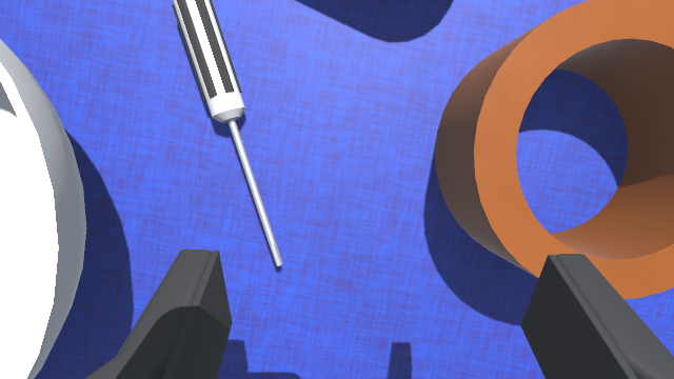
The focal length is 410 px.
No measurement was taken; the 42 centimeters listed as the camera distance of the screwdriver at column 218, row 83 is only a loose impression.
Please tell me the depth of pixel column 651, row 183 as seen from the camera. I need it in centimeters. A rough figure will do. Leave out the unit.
17
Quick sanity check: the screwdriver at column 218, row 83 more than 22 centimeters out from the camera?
No
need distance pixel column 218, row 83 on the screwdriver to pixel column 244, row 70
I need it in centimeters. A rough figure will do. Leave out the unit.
2
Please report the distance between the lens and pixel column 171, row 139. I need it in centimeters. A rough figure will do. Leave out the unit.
18
